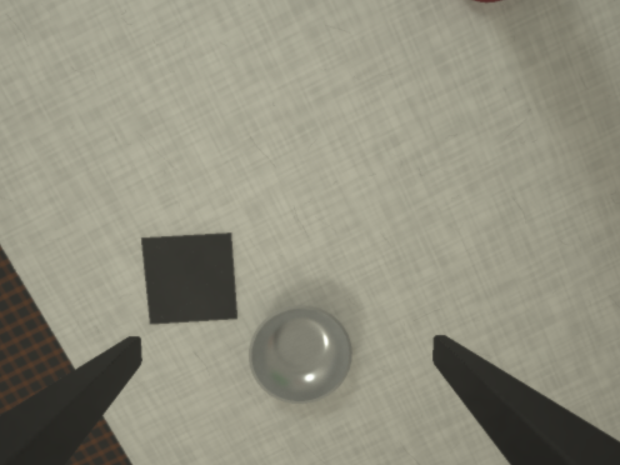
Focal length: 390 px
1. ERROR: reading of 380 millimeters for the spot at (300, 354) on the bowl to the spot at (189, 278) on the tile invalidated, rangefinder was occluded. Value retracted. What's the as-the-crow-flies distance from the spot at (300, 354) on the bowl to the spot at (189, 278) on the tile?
around 139 millimeters
